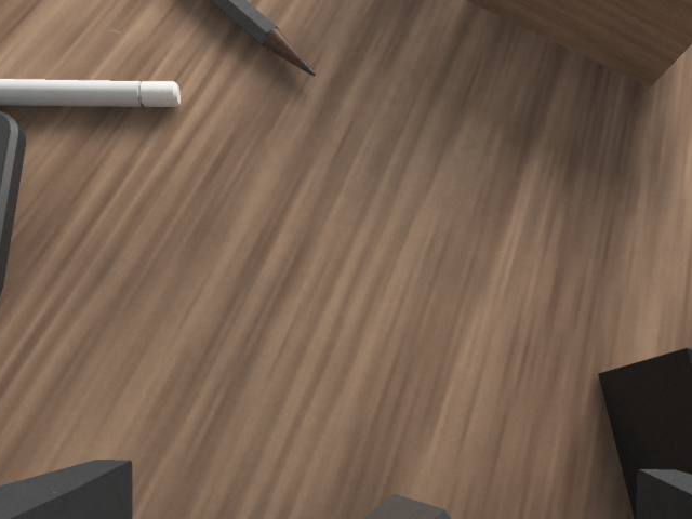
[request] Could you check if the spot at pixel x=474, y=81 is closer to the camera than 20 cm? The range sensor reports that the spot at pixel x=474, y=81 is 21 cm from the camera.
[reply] No.
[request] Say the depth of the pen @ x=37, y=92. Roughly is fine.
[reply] Around 18 cm.
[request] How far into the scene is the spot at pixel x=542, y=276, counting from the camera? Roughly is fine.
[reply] Around 18 cm.
